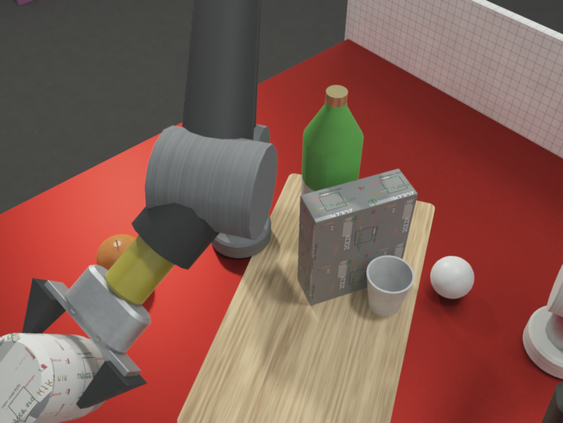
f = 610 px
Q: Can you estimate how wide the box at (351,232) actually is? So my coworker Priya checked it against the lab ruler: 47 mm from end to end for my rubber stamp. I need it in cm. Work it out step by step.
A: Depth ≈ 91.9 cm
Endpoints: (298, 252), (411, 221)
Size in the image = sqrt((411 - 298)^2 + (252 - 221)^2) = 117 px
Real size = depth * size in the image / focal length = 91.9 * 117 / 610 = 17.6 cm
